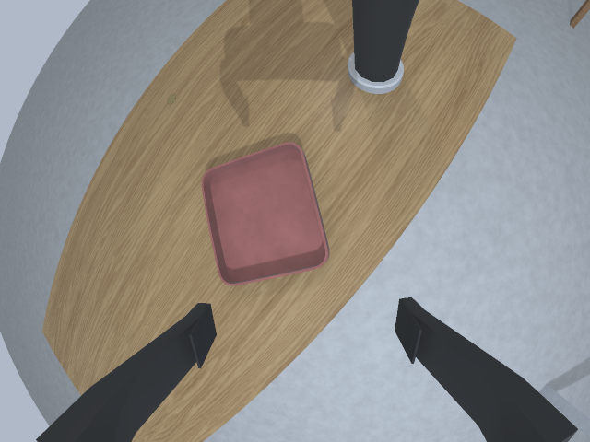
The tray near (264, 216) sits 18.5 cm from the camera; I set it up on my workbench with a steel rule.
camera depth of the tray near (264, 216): 18.5 cm
